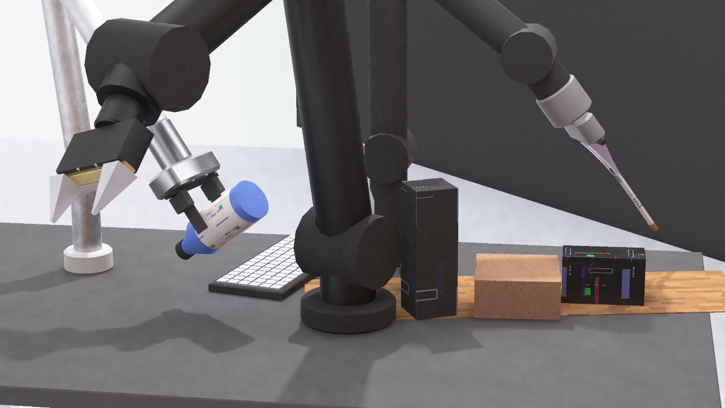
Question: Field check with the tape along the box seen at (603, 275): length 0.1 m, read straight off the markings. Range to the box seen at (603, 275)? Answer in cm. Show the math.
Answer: True span = 10.0 cm (as stated)
Opposite edges: (562, 274), (645, 276)
Span in the image = sqrt((645 - 562)**2 + (276 - 274)**2) = 83 px
Focal length ~ 1560 px
Distance from the camera = focal length * true span / span in the image = 1560 * 10.0 / 83 = 188.0 cm
